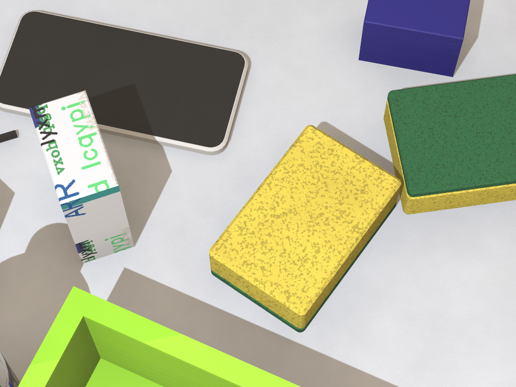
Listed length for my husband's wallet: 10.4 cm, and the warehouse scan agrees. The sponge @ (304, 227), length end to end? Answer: About 10.4 cm.
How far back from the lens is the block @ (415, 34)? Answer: About 72.3 cm.
